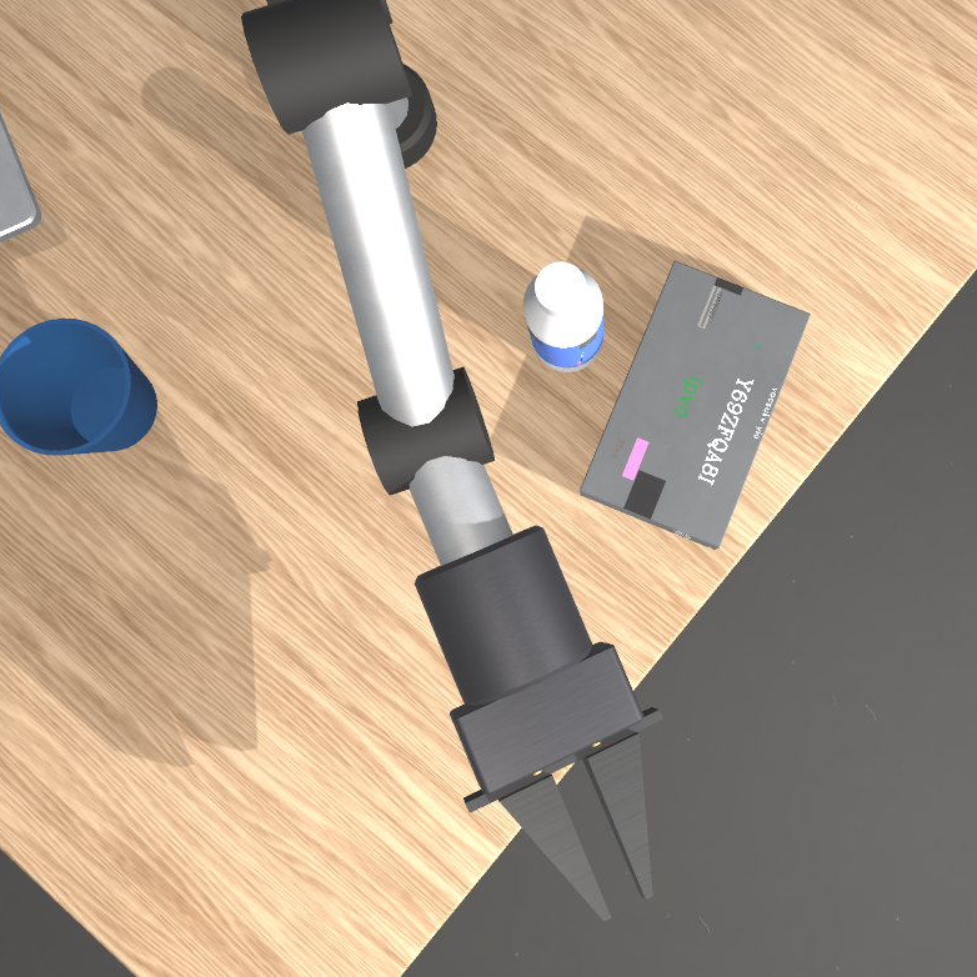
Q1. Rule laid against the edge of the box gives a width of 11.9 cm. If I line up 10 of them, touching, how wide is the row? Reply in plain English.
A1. That would be 119 cm.

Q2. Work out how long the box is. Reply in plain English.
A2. 20.6 cm end to end.

